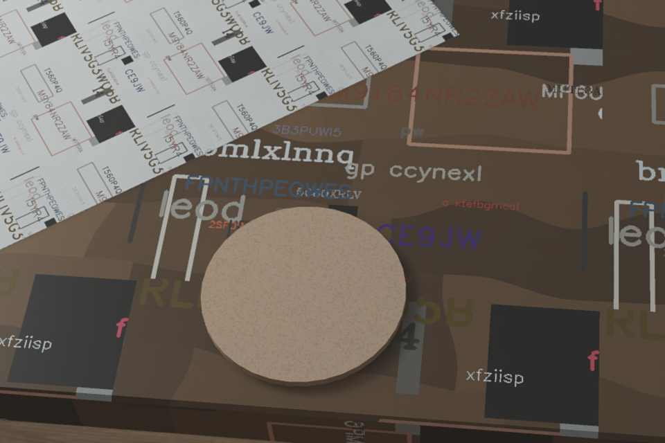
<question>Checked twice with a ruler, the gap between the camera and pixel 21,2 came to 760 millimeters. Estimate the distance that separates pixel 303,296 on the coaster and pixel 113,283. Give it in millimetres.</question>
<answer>88mm</answer>
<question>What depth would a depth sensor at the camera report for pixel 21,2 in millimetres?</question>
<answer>760mm</answer>
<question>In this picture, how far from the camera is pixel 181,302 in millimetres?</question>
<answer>650mm</answer>
